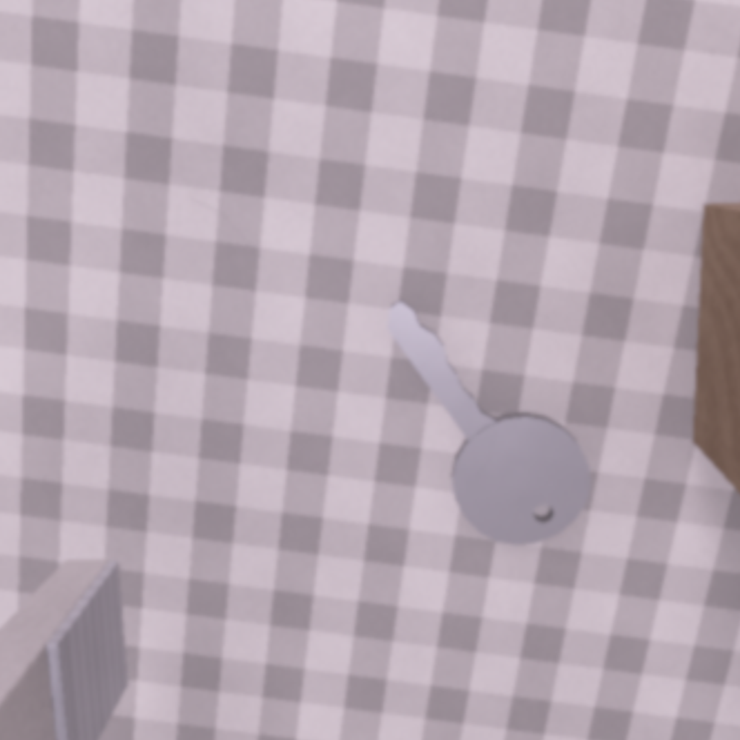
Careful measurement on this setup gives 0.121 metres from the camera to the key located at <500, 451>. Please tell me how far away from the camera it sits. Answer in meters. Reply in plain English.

Seen from the camera, the key located at <500, 451> lies at a depth of 0.121 metres.

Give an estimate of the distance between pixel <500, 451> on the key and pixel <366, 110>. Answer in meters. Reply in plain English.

The straight-line distance between pixel <500, 451> on the key and pixel <366, 110> is 0.056 metres.

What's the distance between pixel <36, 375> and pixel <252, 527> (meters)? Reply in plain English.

The distance from pixel <36, 375> to pixel <252, 527> is 0.042 metres.

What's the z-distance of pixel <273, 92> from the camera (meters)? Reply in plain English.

Measured from the camera, pixel <273, 92> is 0.11 metres away.

